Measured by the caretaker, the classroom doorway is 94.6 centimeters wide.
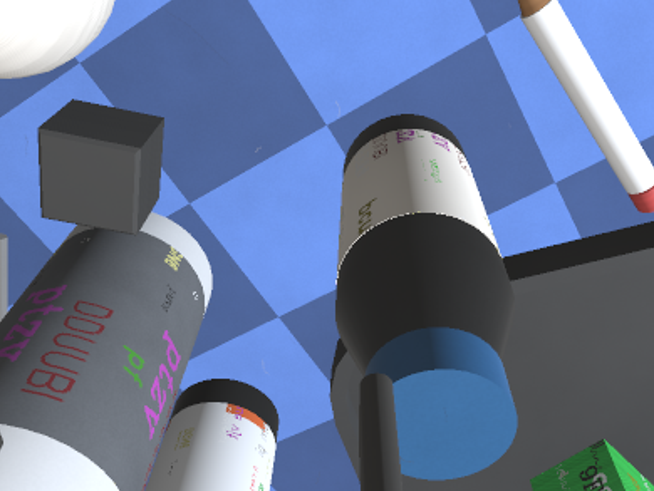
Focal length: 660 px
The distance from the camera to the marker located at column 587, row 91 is 20.8 centimeters.
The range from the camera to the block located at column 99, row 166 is 20.7 centimeters.
